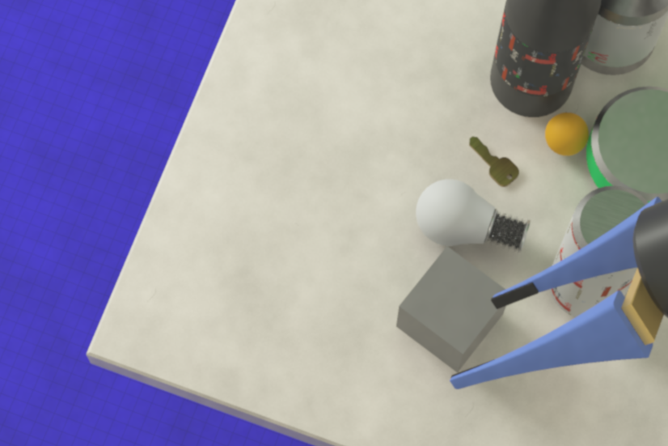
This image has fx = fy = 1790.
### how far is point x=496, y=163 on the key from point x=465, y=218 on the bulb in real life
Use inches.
2.7

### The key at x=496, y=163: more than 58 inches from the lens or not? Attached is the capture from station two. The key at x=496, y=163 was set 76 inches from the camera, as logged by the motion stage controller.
Yes

